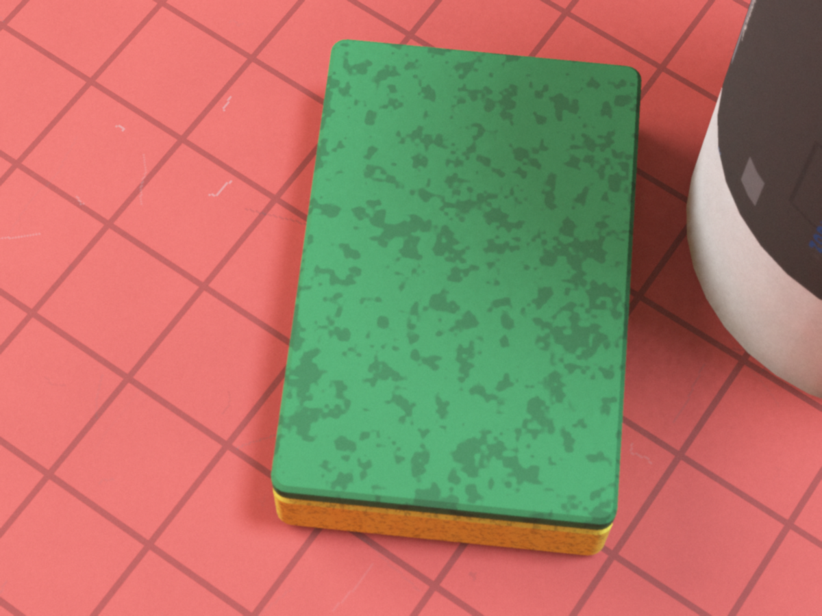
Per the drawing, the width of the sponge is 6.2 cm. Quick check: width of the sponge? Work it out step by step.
Real size = 6.2 cm (from the question)
No estimate is needed, so the answer is 6.2 cm.
